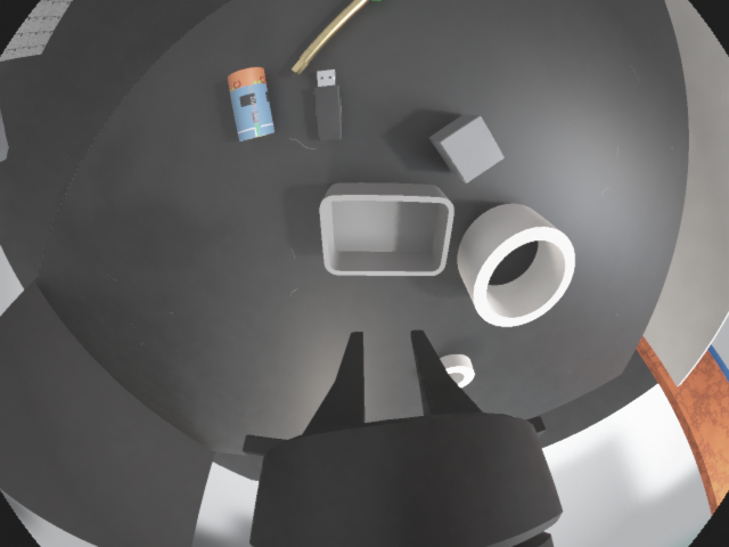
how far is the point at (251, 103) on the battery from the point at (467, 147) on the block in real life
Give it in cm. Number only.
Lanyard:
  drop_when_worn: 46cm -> 14.2
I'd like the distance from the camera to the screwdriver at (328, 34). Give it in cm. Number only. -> 12
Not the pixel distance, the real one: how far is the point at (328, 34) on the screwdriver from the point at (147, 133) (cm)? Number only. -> 18
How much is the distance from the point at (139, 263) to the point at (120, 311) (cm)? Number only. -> 14.6
